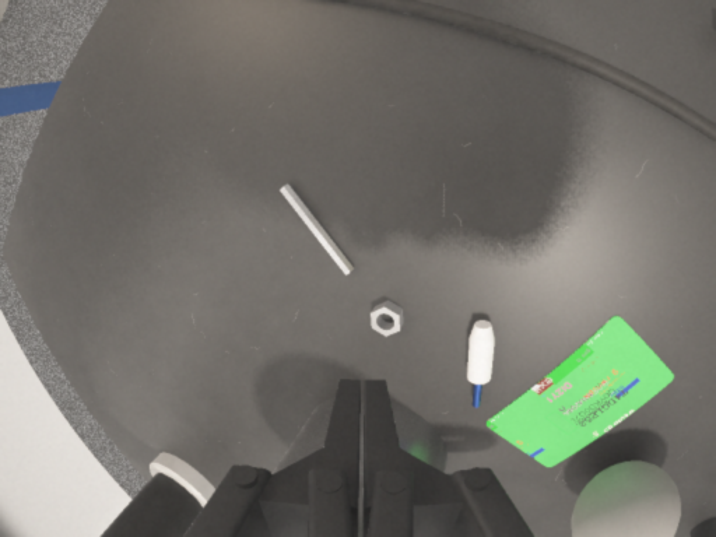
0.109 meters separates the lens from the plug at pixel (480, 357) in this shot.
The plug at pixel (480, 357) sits 0.109 meters from the camera.
